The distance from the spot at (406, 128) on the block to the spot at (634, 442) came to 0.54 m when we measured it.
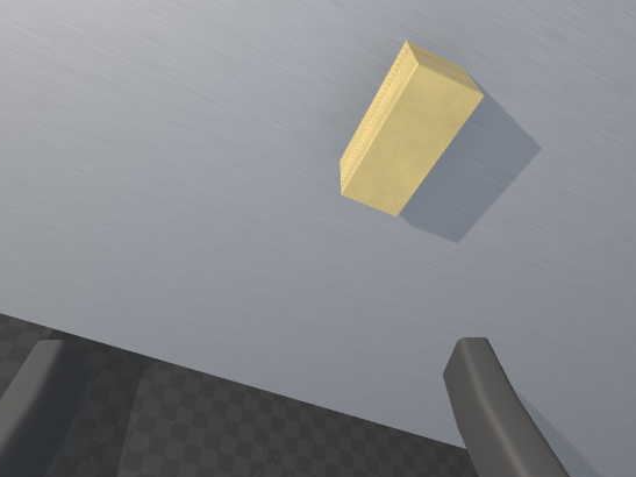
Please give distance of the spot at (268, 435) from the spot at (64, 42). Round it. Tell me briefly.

0.66 m

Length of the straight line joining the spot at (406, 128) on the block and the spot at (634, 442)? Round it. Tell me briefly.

I'll go with the given 0.54 m.

